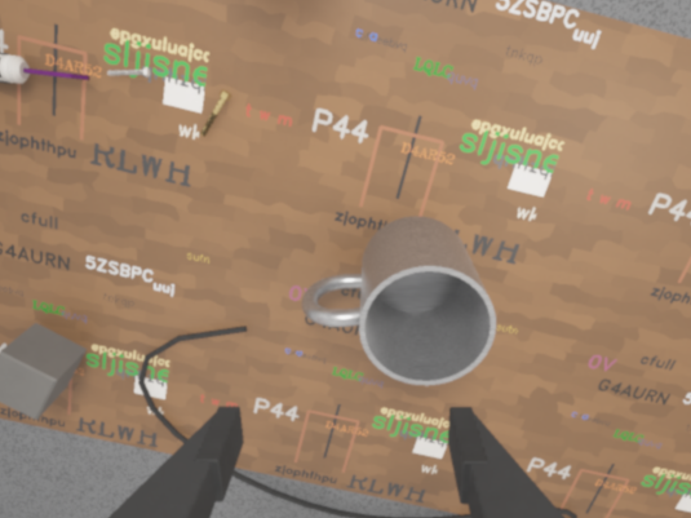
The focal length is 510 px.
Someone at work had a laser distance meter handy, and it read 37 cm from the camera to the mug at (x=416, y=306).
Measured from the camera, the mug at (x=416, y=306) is 37 cm away.
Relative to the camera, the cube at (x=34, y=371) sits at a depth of 36.1 cm.
